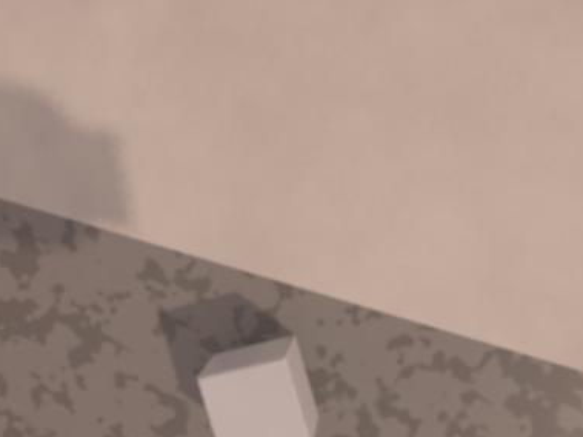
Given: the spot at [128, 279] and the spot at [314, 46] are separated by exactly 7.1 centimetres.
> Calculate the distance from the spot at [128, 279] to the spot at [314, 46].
7.1 centimetres
